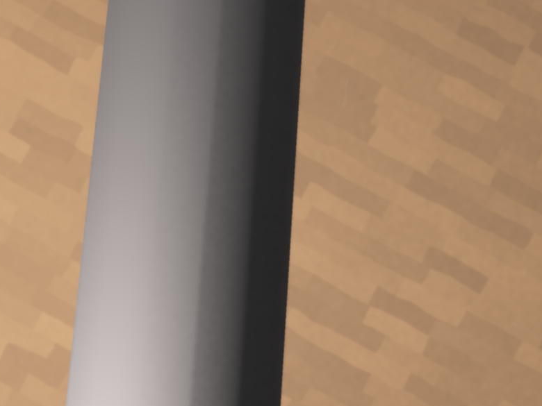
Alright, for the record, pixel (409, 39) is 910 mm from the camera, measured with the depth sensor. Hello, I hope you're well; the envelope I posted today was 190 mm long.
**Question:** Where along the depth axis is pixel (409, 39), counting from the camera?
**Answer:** The camera is 910 mm from pixel (409, 39).

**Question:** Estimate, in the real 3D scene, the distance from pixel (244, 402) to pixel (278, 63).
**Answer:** It comes to 93 mm.

